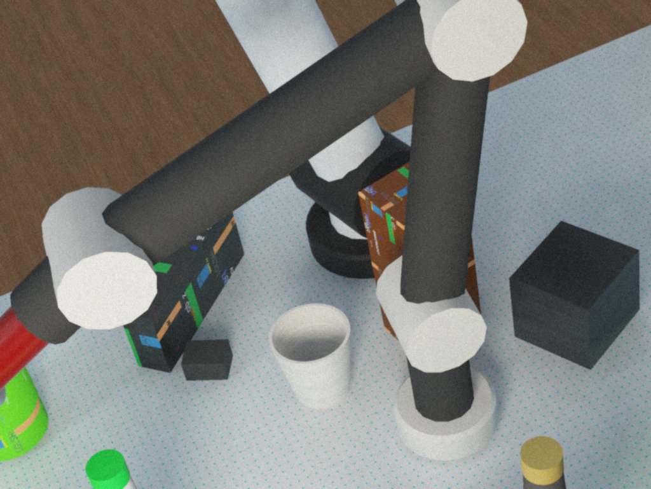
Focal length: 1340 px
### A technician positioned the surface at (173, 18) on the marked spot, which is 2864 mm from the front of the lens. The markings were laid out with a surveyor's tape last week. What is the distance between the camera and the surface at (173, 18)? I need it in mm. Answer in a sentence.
The surface at (173, 18) has a depth from the camera of 2864 mm.

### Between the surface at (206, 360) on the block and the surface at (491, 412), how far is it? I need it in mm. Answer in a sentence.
The vector from the surface at (206, 360) on the block to the surface at (491, 412) has a length of 243 mm.

